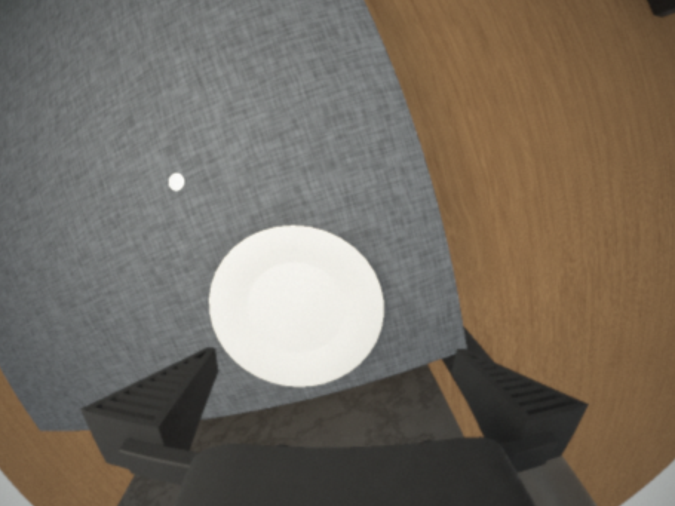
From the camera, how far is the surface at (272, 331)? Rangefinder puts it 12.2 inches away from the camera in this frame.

12.2 inches

